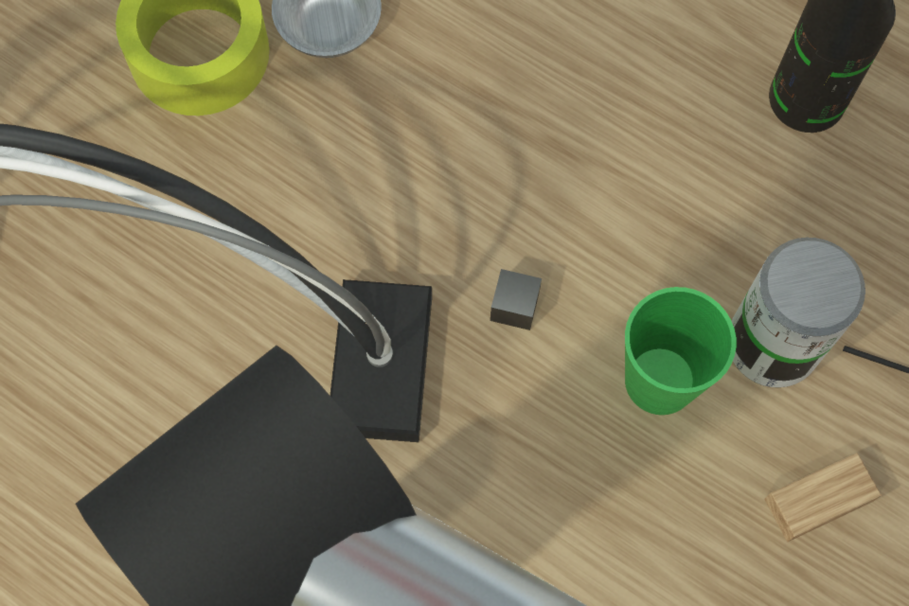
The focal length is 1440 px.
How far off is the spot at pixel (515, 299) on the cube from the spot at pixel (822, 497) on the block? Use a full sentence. Going straight from the spot at pixel (822, 497) on the block to the spot at pixel (515, 299) on the cube covers 0.244 meters.
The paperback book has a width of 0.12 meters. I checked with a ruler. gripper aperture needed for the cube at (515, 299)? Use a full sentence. The width across the cube at (515, 299) works out to 0.03 meters.
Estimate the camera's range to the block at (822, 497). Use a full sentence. The distance between the lens and the block at (822, 497) is 0.956 meters.
